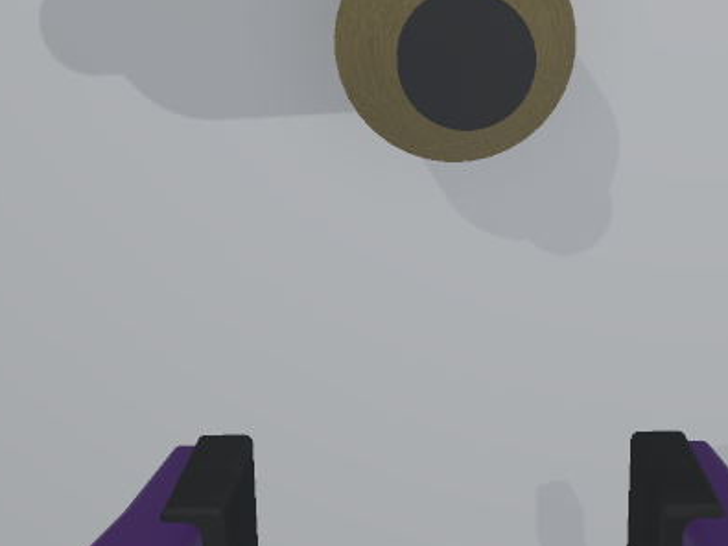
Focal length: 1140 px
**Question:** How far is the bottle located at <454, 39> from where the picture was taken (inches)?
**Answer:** 9.5 inches

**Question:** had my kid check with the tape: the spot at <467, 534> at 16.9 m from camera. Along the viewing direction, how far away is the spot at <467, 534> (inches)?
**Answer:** About 16.9 inches, going by the photo. Is 16.9 m a typo?

